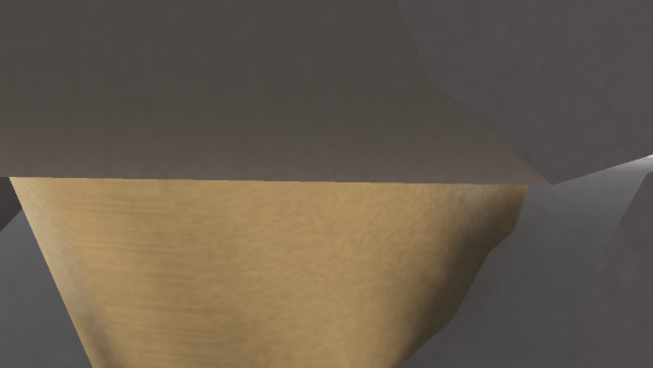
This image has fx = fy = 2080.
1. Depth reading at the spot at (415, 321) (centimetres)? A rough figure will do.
31
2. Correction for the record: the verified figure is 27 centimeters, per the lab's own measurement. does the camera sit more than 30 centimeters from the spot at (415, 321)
no
